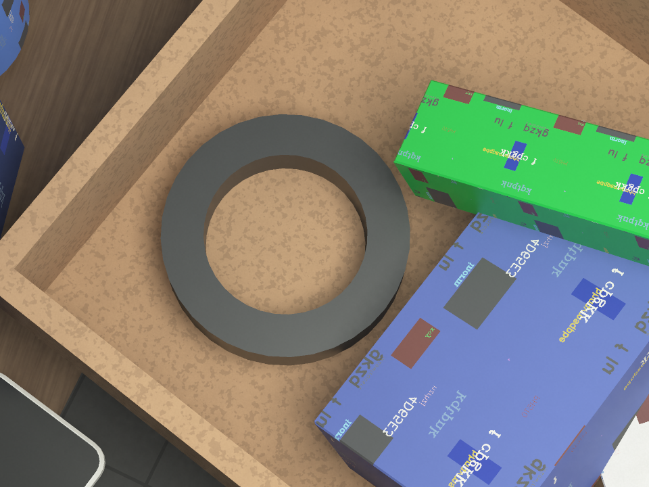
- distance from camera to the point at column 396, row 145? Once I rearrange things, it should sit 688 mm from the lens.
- 868 mm
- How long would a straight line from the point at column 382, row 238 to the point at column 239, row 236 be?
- 71 mm
